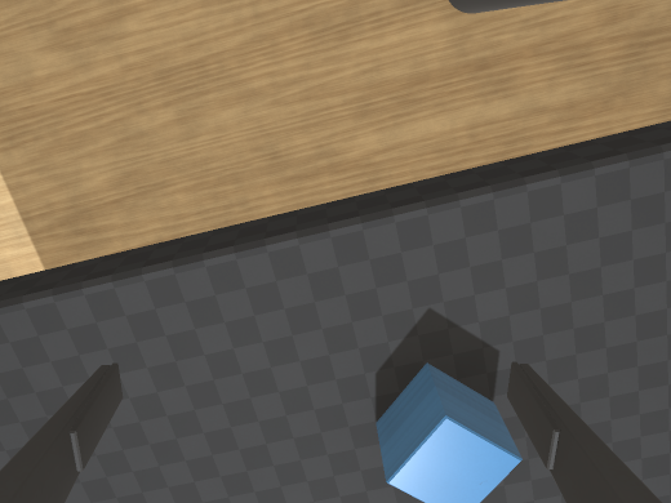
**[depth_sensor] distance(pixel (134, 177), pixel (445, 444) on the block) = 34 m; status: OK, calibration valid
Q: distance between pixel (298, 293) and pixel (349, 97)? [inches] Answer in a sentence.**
That's roughly 30 inches.

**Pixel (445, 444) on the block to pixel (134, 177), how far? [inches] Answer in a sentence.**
Roughly 34.1 inches. The 34 m figure must have the wrong number or unit.

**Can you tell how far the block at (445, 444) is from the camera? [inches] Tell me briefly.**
Approximately 7.3 inches.

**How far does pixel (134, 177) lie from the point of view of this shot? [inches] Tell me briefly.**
About 37.2 inches from the camera.

